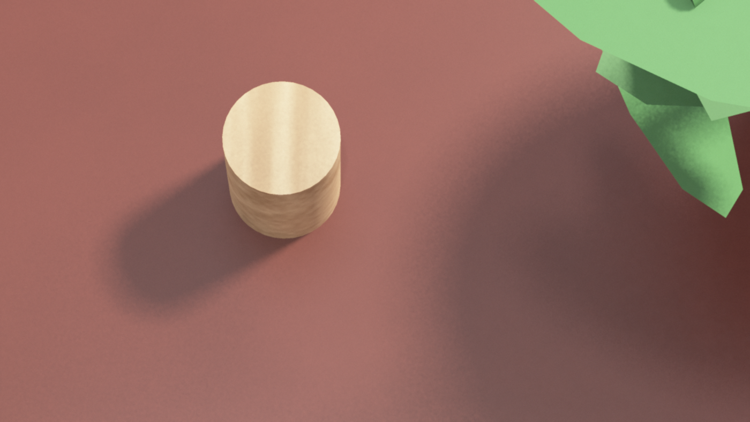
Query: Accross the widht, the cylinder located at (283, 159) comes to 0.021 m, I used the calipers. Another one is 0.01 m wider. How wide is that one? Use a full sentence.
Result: That comes to 0.031 m.
